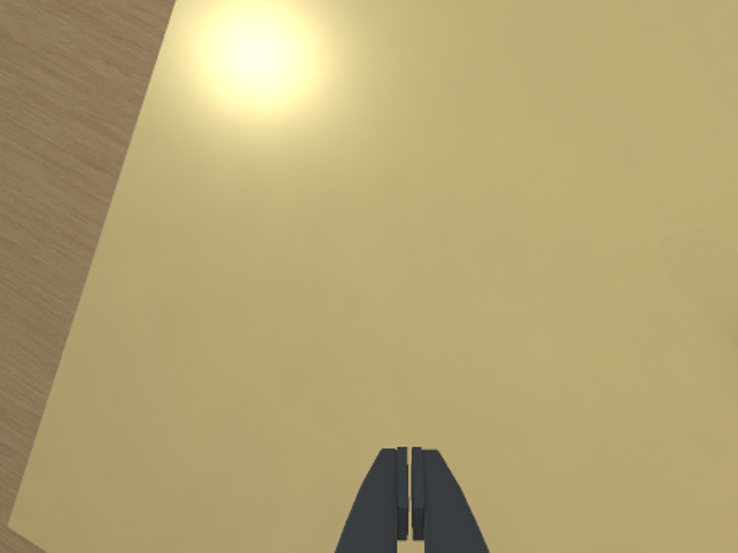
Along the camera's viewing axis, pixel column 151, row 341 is 17.8 inches out.
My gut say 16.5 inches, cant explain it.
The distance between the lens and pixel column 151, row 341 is 17.8 inches.
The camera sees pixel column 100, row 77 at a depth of 56.2 inches.
